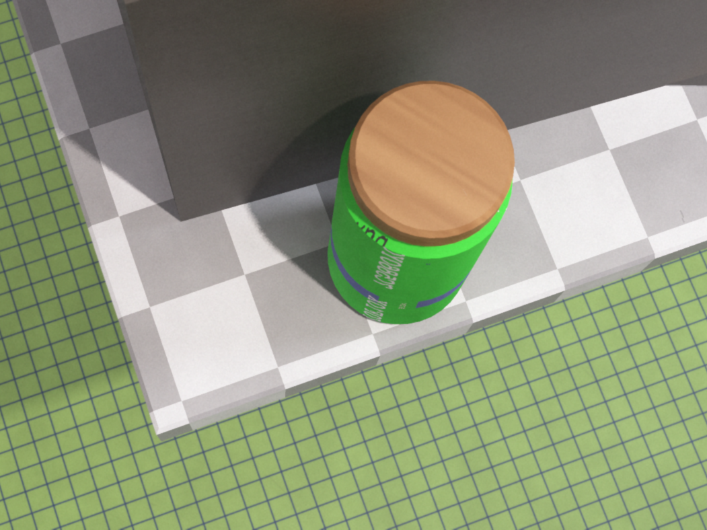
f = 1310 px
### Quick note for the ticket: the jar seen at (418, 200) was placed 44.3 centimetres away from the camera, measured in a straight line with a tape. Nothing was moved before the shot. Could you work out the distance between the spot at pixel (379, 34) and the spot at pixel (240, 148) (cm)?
9.1

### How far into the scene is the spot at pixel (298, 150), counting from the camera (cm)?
53.7

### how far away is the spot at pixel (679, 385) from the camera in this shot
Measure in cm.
154

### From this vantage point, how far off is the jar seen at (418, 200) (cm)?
44.3

